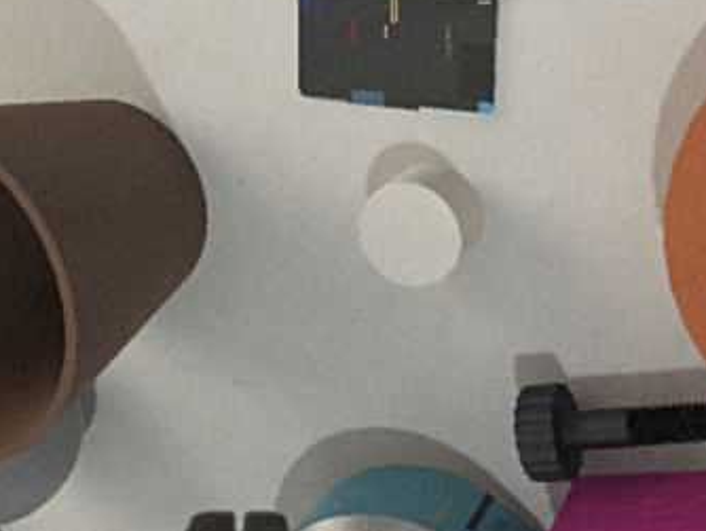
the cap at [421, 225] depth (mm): 278
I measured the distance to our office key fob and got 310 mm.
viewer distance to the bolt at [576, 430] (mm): 282
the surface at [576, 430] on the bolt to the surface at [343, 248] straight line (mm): 78
